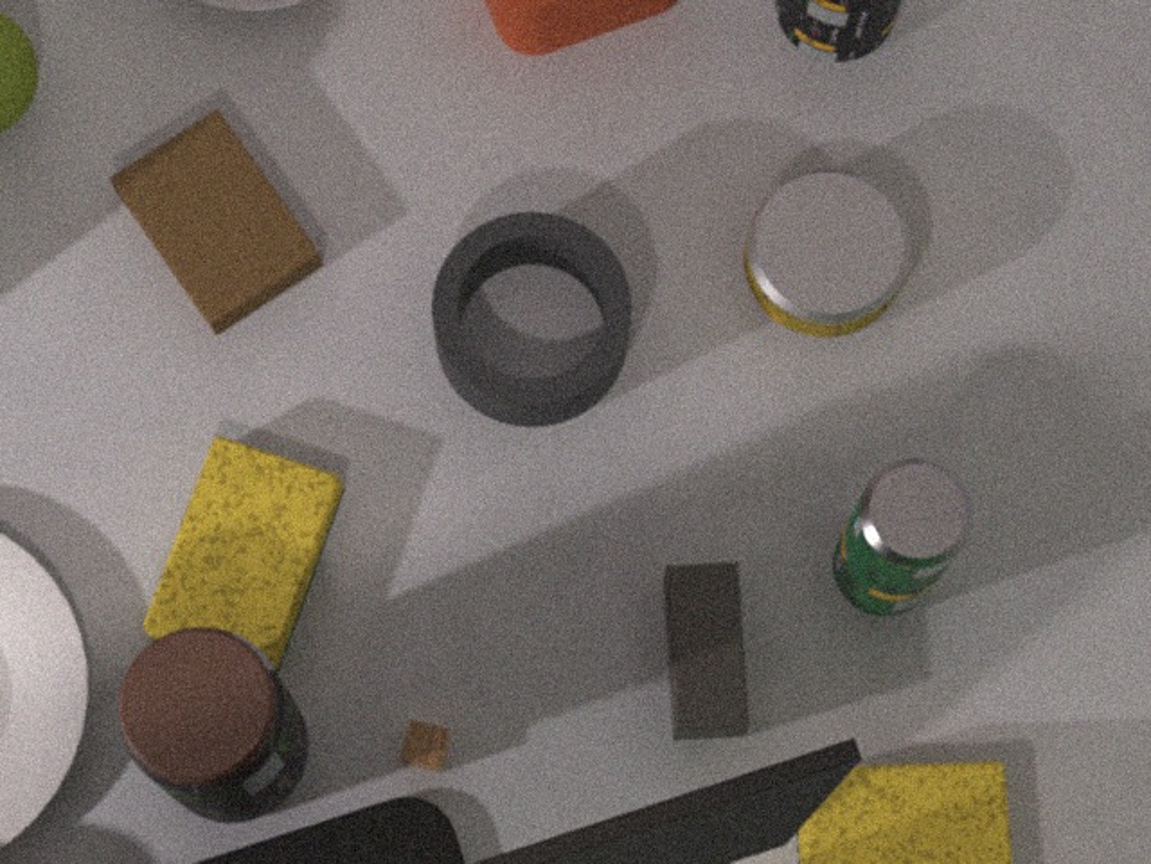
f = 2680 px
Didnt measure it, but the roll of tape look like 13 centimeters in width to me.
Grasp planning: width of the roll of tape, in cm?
10
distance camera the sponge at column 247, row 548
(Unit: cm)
135
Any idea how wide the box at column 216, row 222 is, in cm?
7
